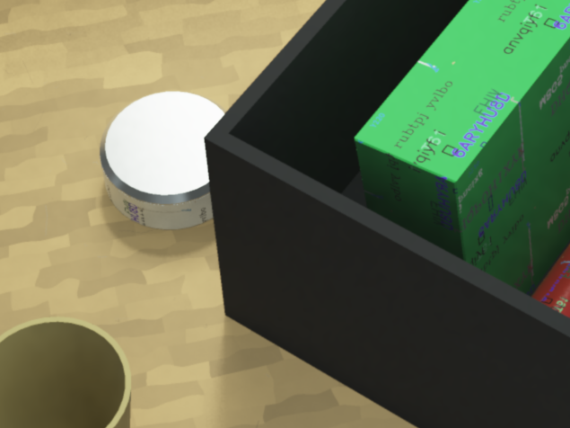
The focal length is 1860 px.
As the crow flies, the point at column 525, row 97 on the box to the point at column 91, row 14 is 37.2 centimetres.
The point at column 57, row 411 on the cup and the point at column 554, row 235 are 29.8 centimetres apart.
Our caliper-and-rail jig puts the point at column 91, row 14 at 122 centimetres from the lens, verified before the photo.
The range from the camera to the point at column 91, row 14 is 122 centimetres.
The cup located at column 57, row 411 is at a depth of 101.8 centimetres.
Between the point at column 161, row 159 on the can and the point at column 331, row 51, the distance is 14.9 centimetres.
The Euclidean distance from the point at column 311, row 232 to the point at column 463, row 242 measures 8 centimetres.
